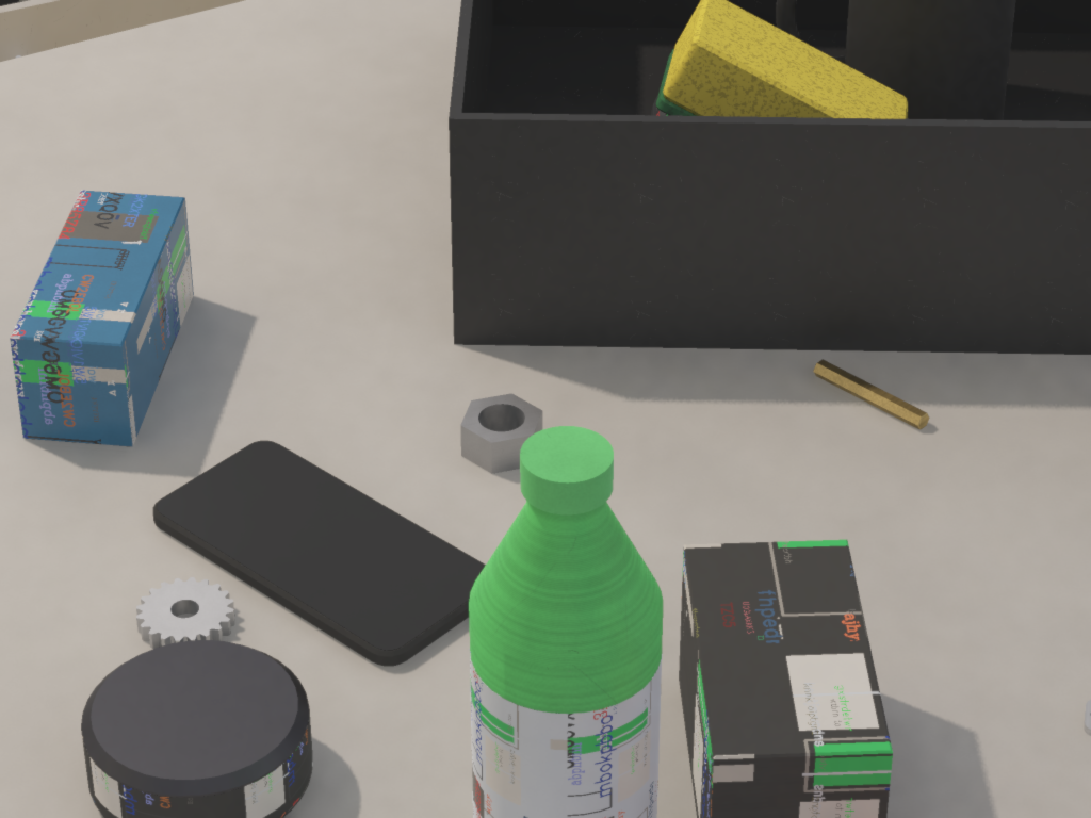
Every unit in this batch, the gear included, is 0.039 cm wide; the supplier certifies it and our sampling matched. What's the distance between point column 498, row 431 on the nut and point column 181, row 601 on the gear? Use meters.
about 0.162 metres
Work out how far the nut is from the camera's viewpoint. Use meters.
about 1.25 metres
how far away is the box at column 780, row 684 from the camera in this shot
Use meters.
about 1.041 metres
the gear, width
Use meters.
I think there's been a mix-up: it looks like 0.039 metres, not 0.039 cm.
